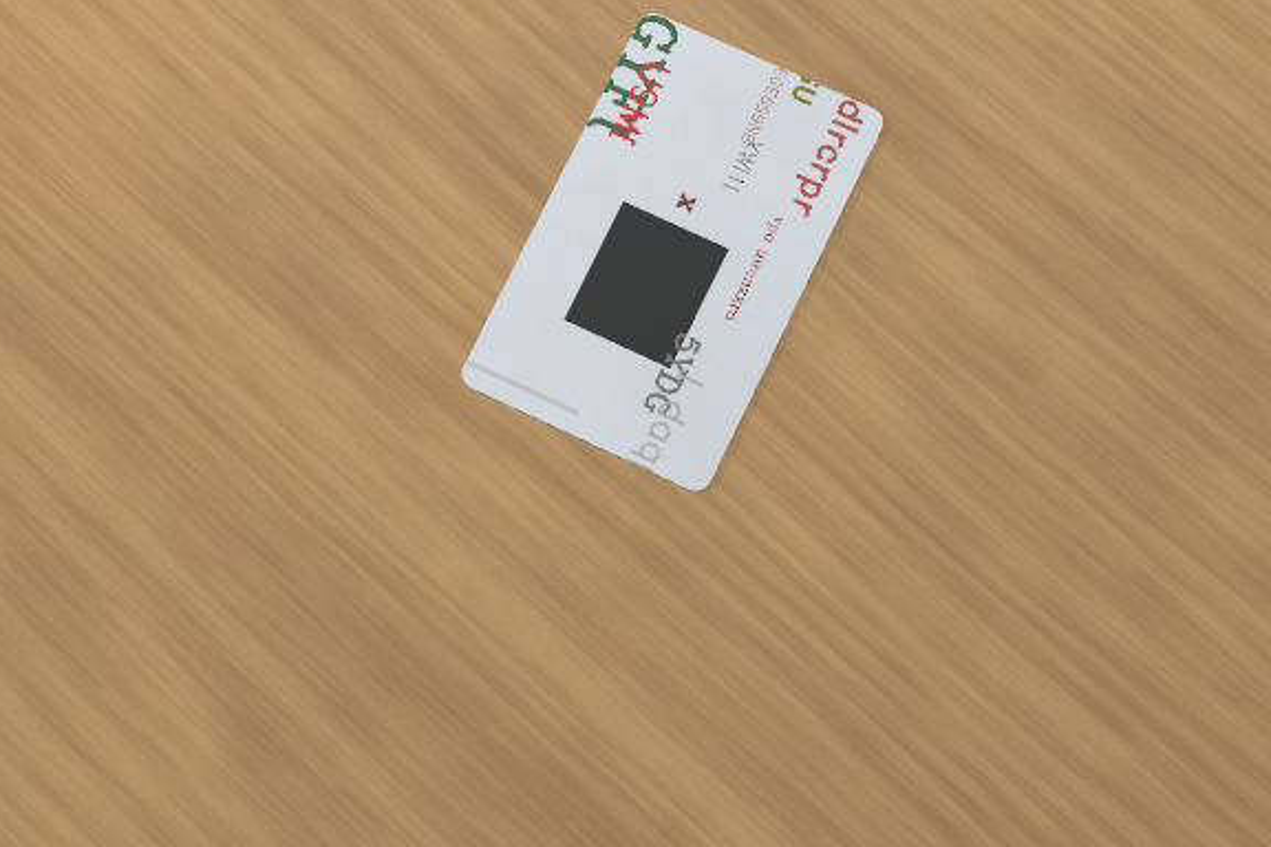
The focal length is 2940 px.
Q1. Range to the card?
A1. Approximately 23 inches.

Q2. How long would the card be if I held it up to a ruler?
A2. Approximately 3.4 inches.

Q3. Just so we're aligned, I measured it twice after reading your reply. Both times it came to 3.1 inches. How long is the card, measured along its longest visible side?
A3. 3.1 inches.

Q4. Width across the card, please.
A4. Approximately 1.9 inches.

